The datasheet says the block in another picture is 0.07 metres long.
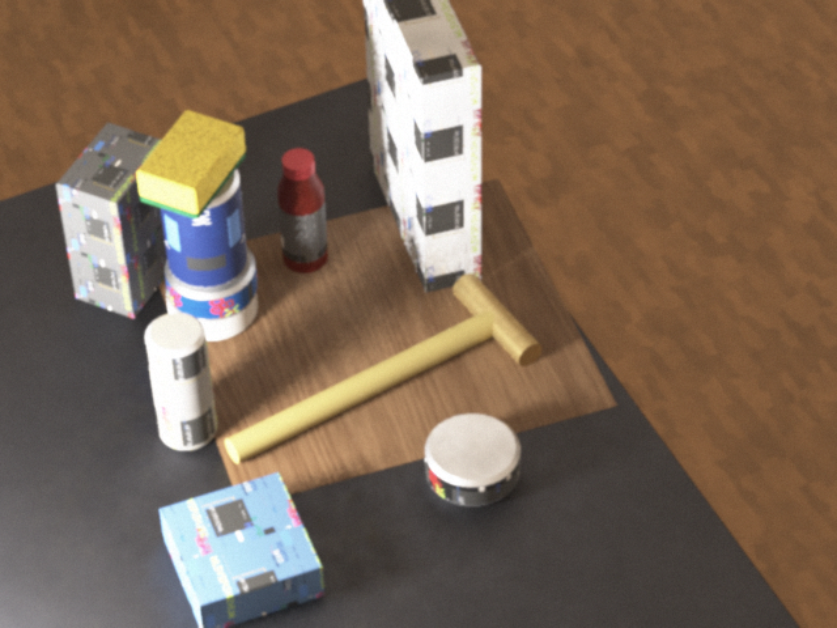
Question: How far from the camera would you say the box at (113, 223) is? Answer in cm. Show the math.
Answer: True size ≈ 18.2 cm
Endpoints: (107, 123), (116, 311)
Size in pixels = sqrt((116 - 107)^2 + (311 - 123)^2) = 188 px
Focal length ≈ 2420 px
Depth = focal length * true size / size in pixels = 2420 * 18.2 / 188 = 234.3 cm
